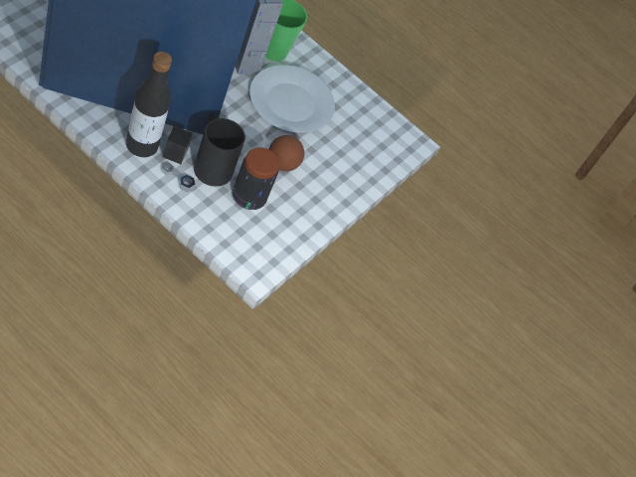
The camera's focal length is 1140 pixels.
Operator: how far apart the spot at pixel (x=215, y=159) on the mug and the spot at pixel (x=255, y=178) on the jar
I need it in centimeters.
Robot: The Euclidean distance from the spot at pixel (x=215, y=159) on the mug to the spot at pixel (x=255, y=178) on the jar measures 8 centimetres.
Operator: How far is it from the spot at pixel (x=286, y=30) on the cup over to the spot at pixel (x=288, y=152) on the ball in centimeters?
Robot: The spot at pixel (x=286, y=30) on the cup and the spot at pixel (x=288, y=152) on the ball are 27 centimetres apart.
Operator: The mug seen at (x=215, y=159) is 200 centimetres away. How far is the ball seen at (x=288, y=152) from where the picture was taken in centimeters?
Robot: Measured from the camera, the ball seen at (x=288, y=152) is 207 centimetres away.
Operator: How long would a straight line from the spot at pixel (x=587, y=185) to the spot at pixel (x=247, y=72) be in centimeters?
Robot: Taking depth into account, the spot at pixel (x=587, y=185) and the spot at pixel (x=247, y=72) are 140 centimetres apart.
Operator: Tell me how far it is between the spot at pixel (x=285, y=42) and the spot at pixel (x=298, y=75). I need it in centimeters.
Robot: The Euclidean distance from the spot at pixel (x=285, y=42) to the spot at pixel (x=298, y=75) measures 7 centimetres.
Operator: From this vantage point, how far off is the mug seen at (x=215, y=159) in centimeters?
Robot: Along the camera's viewing axis, the mug seen at (x=215, y=159) is 200 centimetres out.
